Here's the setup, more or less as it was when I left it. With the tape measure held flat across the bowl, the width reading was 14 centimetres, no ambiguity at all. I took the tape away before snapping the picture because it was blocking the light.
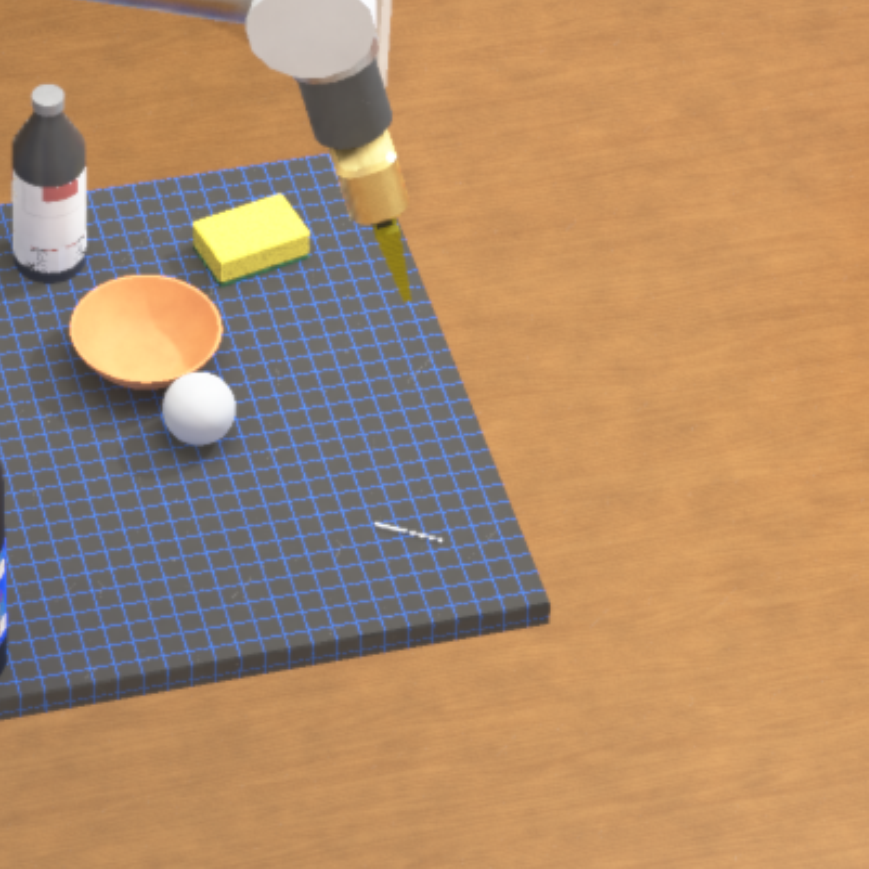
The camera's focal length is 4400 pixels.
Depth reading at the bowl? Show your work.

True size = 14.0 cm (from the question)
Opposite edges: (72, 332), (219, 332)
Apparent size = 219 - 72 = 147 px
Depth = focal length · true size / apparent size = 4400 · 14.0 / 147 = 419.0 cm
